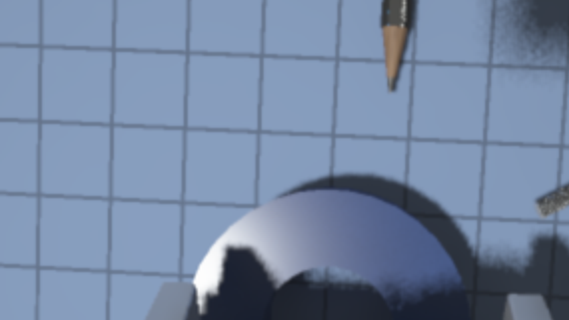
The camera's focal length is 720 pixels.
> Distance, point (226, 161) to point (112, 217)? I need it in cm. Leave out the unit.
3.4
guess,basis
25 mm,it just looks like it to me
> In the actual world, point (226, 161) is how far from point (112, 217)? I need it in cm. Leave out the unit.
3.4
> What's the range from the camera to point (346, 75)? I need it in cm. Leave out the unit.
18.7
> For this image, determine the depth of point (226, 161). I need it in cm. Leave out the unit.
19.1
